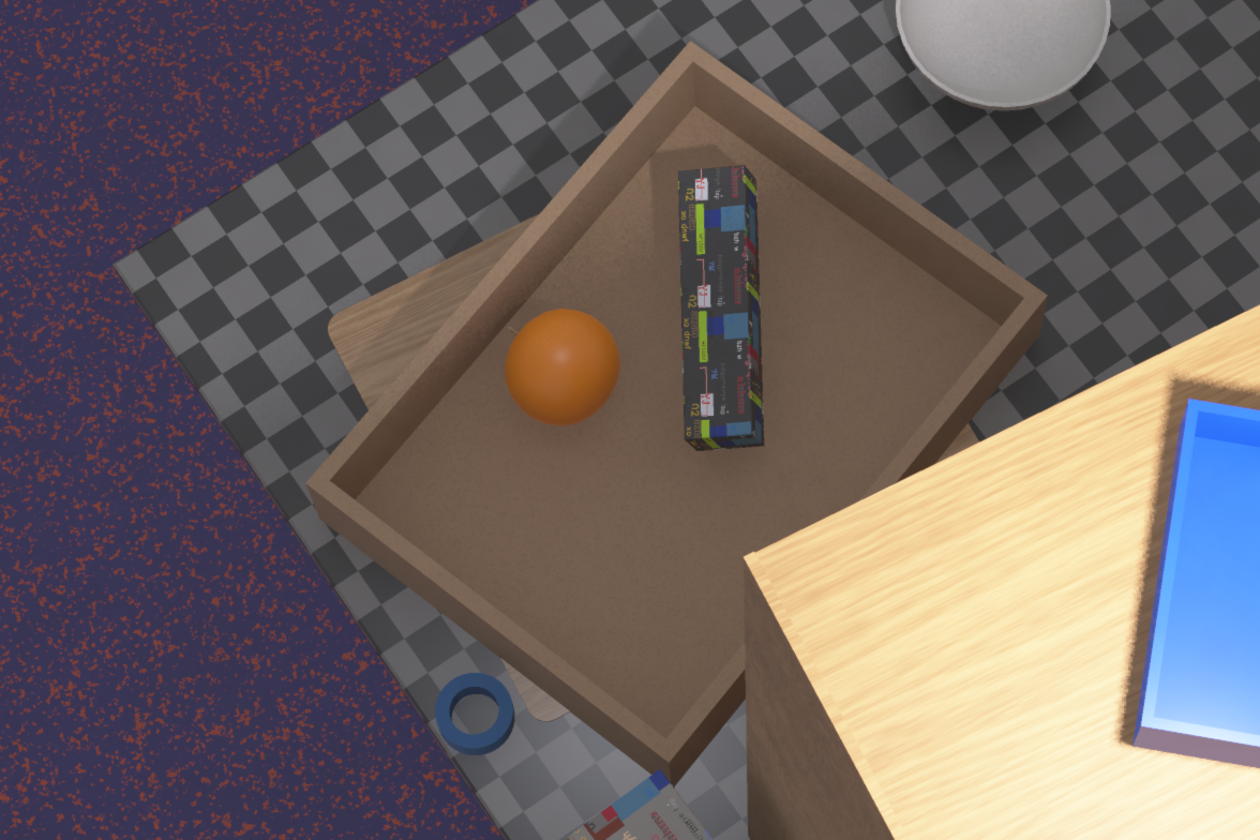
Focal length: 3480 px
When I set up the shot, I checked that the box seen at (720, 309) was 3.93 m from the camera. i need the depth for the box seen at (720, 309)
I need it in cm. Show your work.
Distance from the camera = 393.0 cm (as stated)
There's nothing to calculate: the depth is 393.0 cm.
